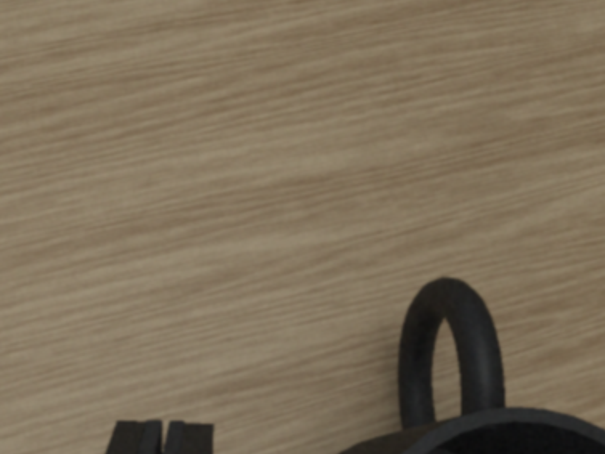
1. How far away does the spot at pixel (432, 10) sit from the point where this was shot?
The depth is 297 millimeters.
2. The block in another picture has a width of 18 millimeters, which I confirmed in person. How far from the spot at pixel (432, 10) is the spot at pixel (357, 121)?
Around 55 millimeters, point to point.
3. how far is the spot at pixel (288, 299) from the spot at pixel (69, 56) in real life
About 113 millimeters, straight-line.
